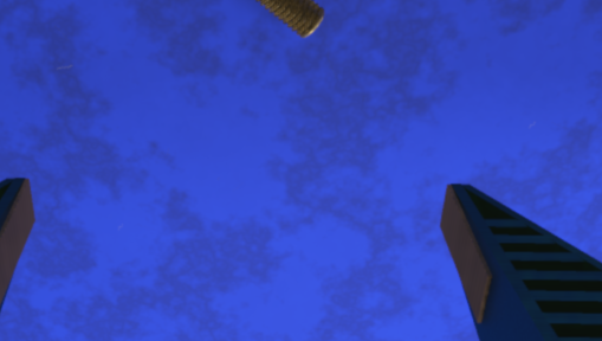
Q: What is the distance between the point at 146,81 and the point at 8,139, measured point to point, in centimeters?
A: 5.7
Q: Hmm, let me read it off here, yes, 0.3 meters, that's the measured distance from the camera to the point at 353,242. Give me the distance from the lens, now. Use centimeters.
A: 30
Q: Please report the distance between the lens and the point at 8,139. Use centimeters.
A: 26.3
